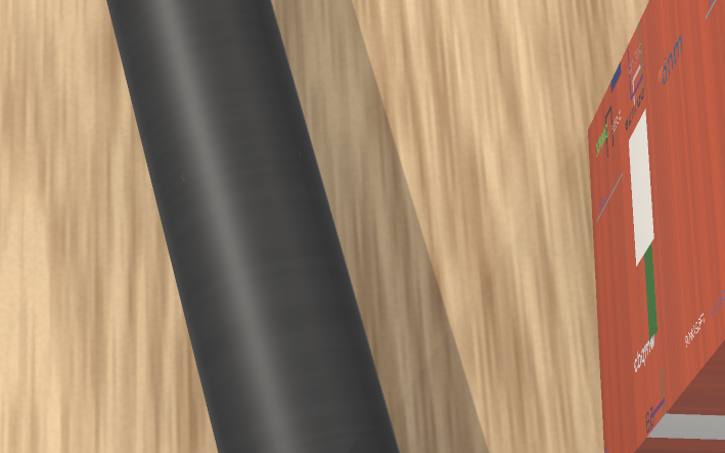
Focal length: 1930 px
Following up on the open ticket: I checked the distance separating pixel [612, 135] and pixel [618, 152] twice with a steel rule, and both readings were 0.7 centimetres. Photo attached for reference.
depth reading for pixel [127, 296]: 37.6 centimetres
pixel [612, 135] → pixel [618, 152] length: 0.7 centimetres
